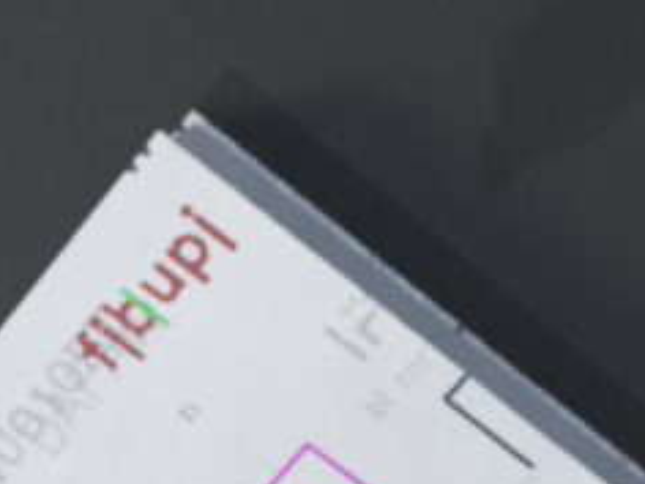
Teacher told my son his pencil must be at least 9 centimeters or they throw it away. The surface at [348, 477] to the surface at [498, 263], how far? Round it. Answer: 6 centimeters
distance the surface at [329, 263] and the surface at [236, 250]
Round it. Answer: 2 centimeters
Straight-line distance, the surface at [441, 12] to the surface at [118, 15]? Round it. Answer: 7 centimeters
